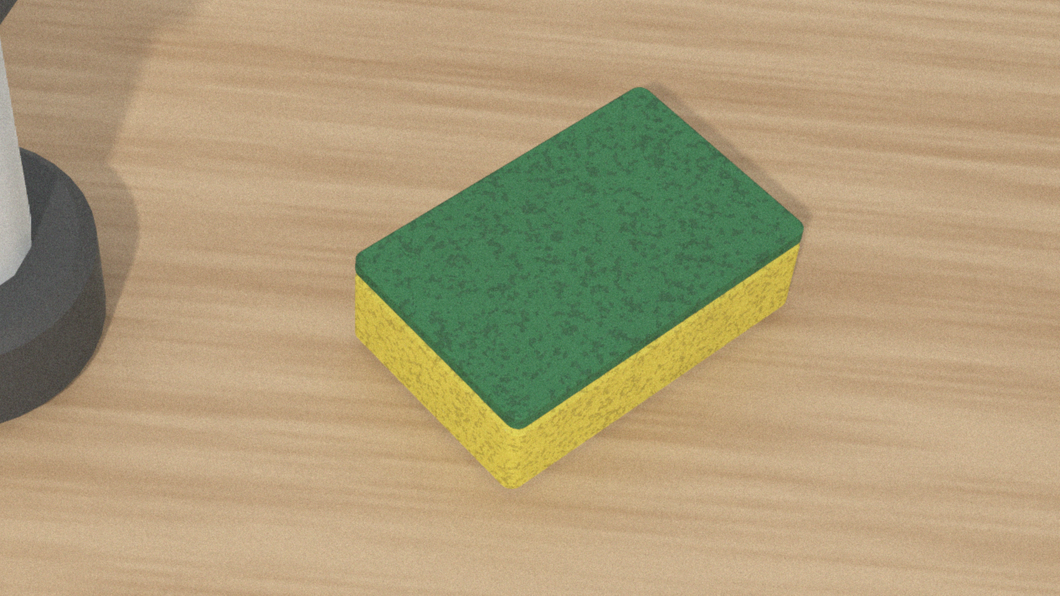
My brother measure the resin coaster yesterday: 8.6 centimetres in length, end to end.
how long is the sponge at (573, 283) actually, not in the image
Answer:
10.5 centimetres
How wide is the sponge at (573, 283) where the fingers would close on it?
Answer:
7.1 centimetres
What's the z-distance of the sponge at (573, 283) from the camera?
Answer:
56.1 centimetres
